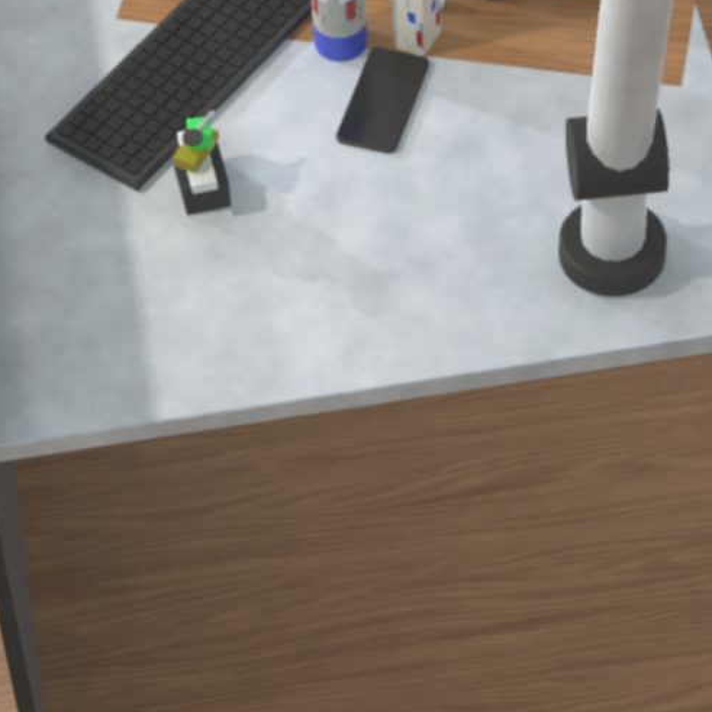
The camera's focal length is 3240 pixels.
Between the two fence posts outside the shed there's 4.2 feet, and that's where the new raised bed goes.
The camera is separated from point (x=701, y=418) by 14 feet.
